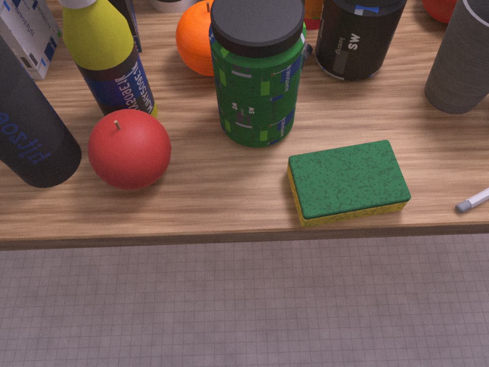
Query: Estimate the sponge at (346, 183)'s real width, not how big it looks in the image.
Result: 2.5 inches
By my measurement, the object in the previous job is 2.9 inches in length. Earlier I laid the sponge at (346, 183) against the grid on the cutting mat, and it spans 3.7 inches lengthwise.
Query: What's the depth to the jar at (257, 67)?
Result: 11.7 inches
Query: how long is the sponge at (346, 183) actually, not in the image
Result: 3.7 inches
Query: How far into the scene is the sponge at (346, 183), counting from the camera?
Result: 13.9 inches
